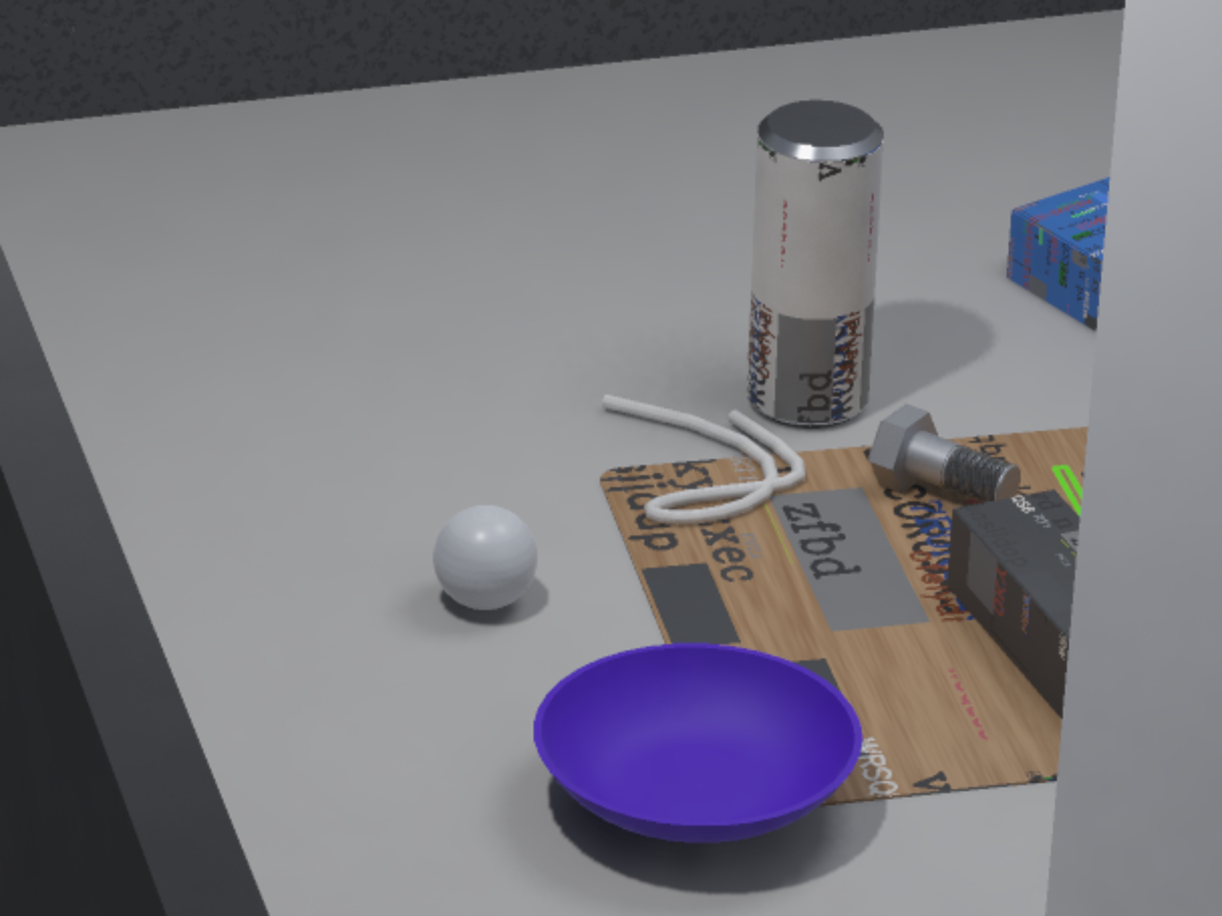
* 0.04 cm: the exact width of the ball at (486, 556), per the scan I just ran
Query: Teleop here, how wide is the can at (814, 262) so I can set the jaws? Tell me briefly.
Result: Close to 0.05 m.
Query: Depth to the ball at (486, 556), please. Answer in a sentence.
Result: I'd say 1.79 m.
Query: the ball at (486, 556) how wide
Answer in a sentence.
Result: 0.04 cm can't be right. It looks like about 0.04 m.
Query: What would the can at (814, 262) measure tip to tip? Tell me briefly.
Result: Roughly 0.14 m at its longest.
